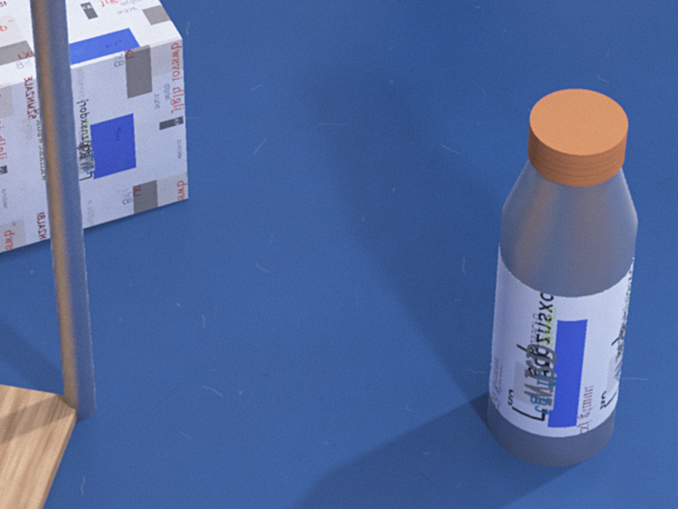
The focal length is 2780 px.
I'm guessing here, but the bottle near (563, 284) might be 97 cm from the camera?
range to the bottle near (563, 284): 86.5 cm.
